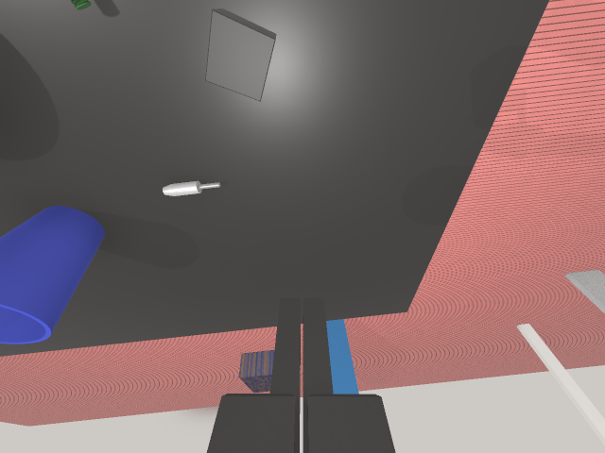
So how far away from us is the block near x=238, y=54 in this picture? Approx. 120 mm.
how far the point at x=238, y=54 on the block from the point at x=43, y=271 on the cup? Approx. 202 mm.
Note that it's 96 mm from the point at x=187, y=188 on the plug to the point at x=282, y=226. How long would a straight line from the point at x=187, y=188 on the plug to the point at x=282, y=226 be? 96 mm.
